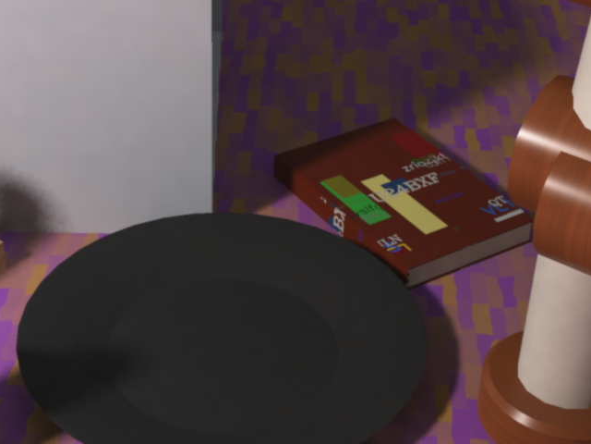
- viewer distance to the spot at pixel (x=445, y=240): 90.6 centimeters
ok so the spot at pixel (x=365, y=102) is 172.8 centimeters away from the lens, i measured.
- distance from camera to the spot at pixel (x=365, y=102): 172.8 centimeters
